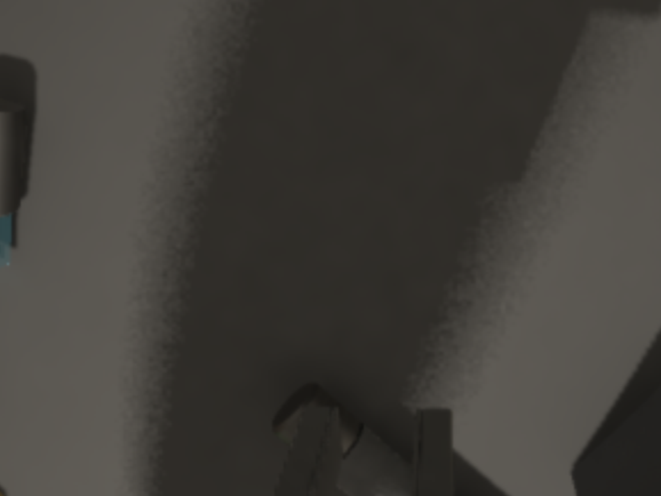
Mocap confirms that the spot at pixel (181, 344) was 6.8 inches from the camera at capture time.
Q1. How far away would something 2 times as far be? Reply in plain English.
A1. That would be 13.6 inches.

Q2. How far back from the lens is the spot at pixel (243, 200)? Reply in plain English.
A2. 6 inches.

